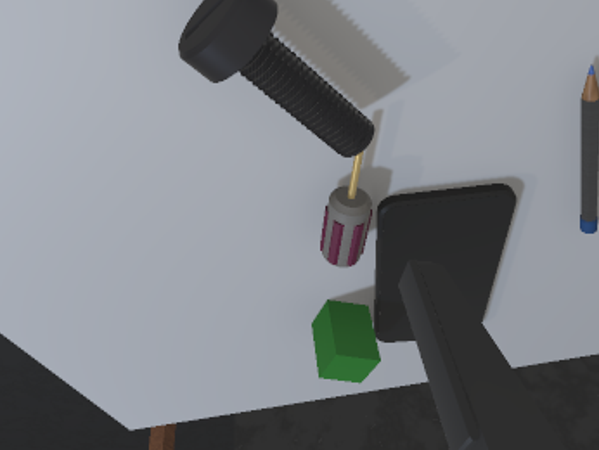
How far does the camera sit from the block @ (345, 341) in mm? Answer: approximately 340 mm
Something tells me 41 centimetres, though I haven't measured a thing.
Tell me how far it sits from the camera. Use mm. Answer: approximately 340 mm
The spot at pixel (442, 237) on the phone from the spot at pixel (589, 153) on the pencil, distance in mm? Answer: approximately 80 mm
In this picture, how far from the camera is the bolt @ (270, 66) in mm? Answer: approximately 187 mm
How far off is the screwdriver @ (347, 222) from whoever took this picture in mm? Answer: approximately 266 mm
